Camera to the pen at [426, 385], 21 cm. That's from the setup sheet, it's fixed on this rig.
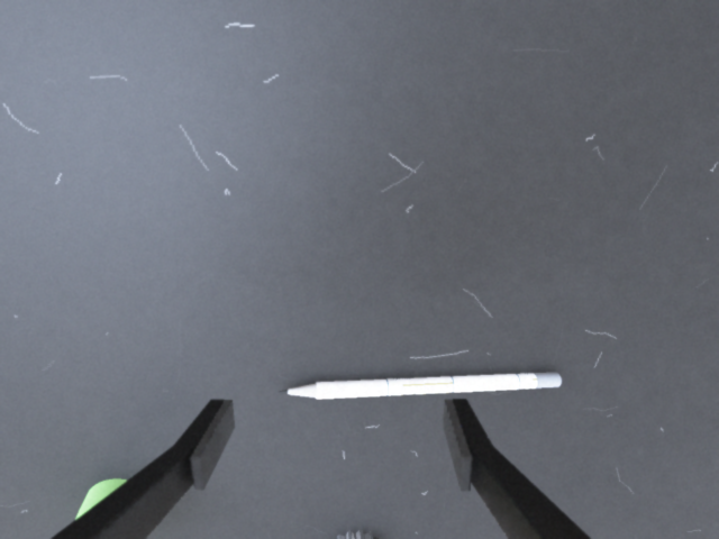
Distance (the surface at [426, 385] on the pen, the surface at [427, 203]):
8.9 cm.
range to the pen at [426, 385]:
21 cm.
